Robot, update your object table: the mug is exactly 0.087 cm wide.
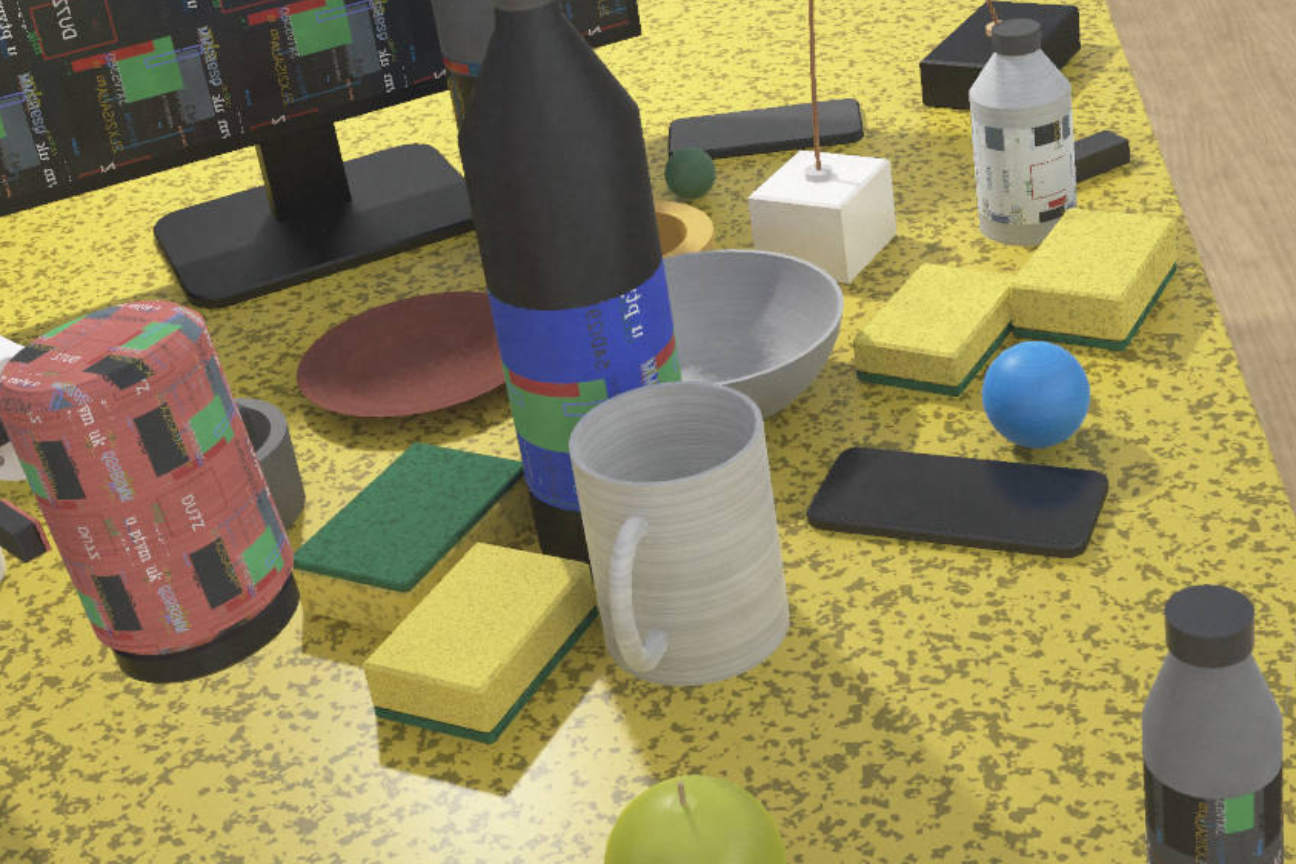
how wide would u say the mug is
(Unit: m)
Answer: Roughly 0.087 m. The 0.087 cm figure must have the wrong number or unit.
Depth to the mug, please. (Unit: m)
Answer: 0.908 m
